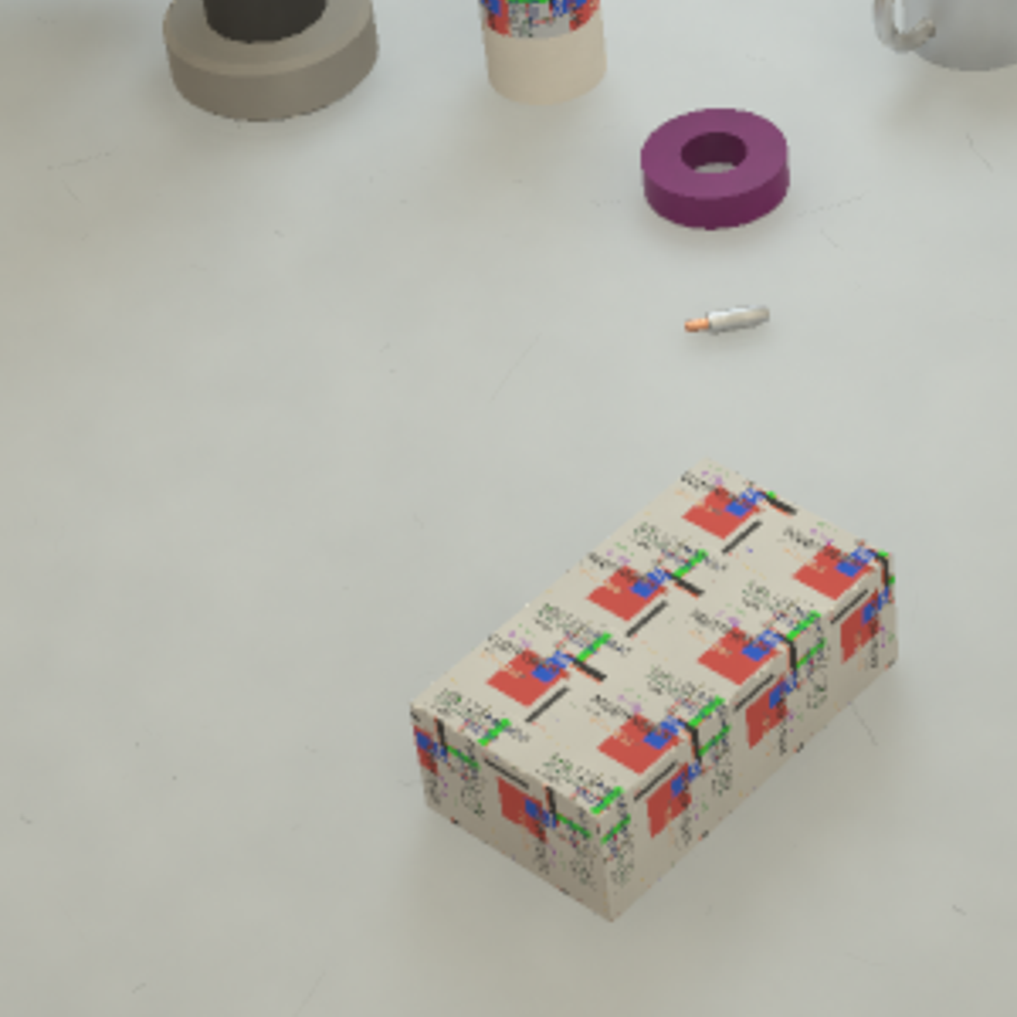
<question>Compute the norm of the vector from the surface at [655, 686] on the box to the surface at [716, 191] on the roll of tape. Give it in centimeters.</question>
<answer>The distance is about 36 cm.</answer>
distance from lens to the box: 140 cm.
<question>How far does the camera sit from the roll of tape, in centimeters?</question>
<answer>It's 170 cm away.</answer>
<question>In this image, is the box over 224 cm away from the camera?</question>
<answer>No</answer>
